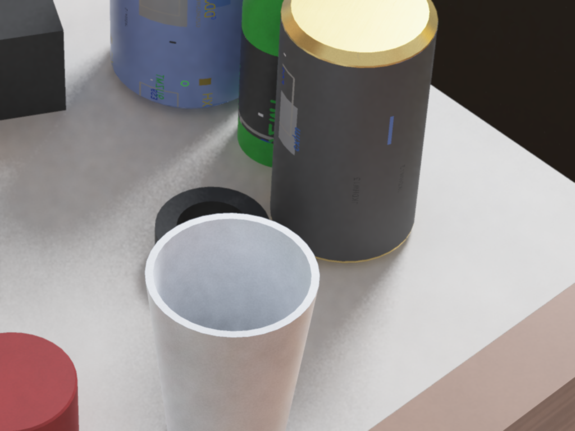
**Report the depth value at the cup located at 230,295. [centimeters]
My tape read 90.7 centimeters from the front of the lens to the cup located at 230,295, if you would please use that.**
90.7 centimeters

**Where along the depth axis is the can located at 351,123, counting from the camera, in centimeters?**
94.4 centimeters

